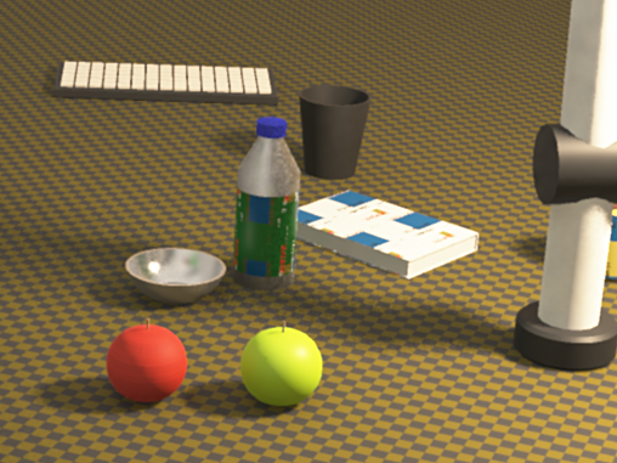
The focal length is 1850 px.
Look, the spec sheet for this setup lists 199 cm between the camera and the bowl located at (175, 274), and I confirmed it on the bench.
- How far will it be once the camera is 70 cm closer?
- 129 cm
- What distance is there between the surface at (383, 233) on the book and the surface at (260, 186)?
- about 22 cm
